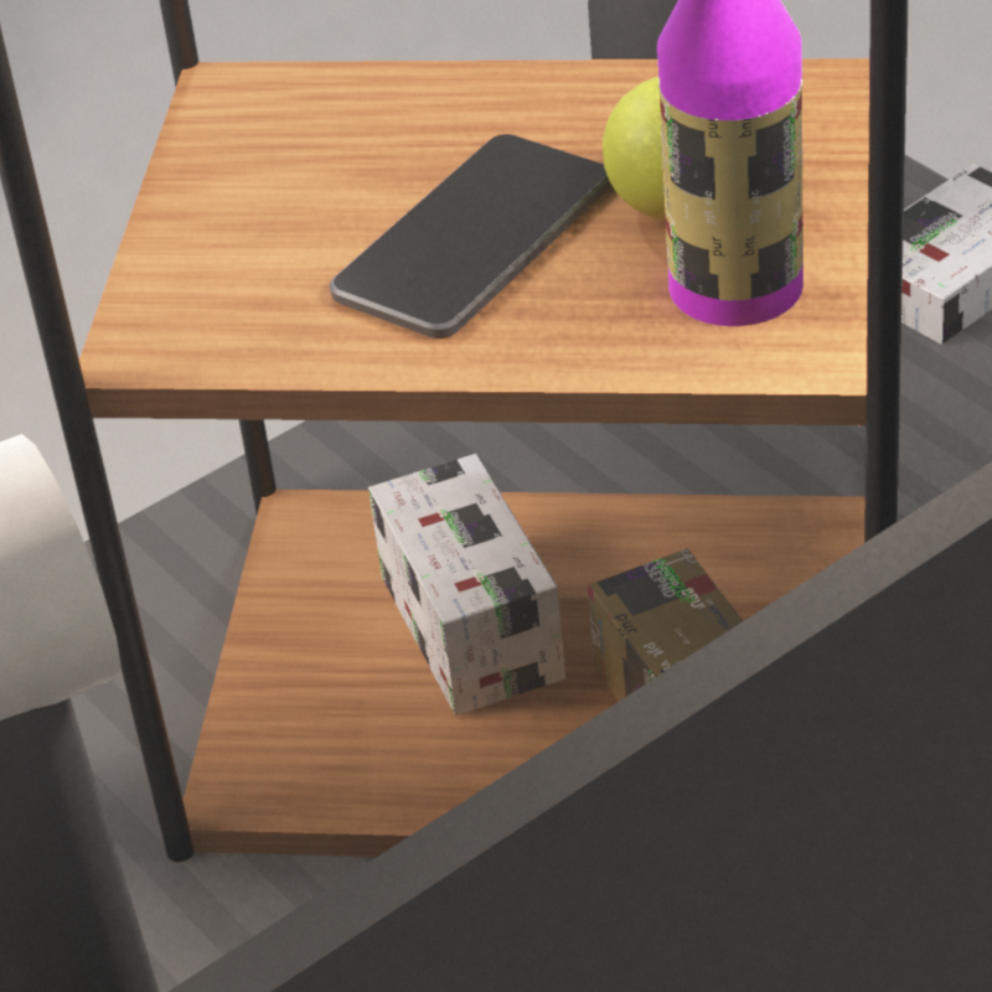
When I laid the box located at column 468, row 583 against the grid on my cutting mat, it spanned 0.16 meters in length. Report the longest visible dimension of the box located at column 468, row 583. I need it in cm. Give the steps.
True size ≈ 16.0 cm, as given
No estimate is needed, so the answer is 16.0 cm.
